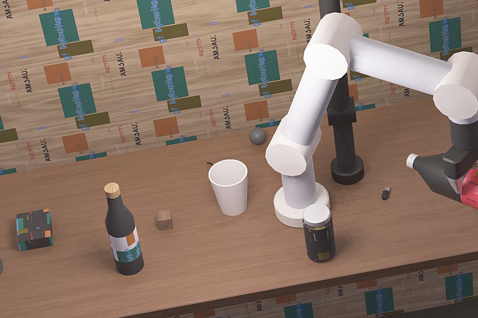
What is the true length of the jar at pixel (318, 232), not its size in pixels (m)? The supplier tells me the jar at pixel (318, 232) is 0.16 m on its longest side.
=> 0.16 m
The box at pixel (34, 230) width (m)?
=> Around 0.09 m
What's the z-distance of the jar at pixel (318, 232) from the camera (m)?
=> Around 4.61 m
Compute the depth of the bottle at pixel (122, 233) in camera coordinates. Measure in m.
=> Around 4.61 m
